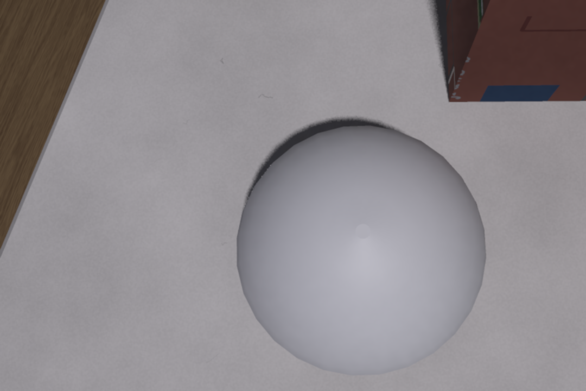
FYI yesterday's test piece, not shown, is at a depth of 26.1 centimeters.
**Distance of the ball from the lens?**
18.2 centimeters

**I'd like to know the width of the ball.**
6.3 centimeters

